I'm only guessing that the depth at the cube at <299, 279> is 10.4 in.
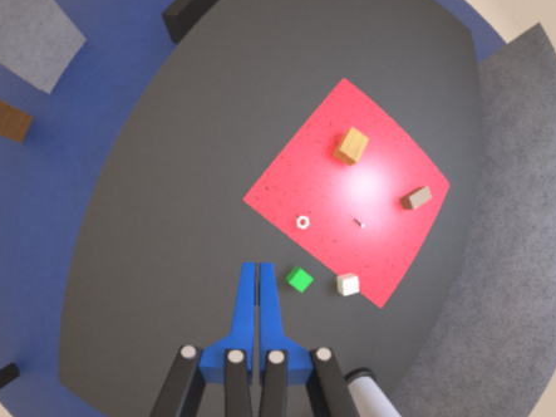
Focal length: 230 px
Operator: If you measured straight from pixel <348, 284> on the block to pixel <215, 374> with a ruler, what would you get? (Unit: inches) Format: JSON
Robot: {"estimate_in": 13.8}
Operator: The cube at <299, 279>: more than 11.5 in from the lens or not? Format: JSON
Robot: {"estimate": true}
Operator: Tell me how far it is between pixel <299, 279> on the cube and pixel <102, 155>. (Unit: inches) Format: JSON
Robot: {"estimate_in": 51.3}
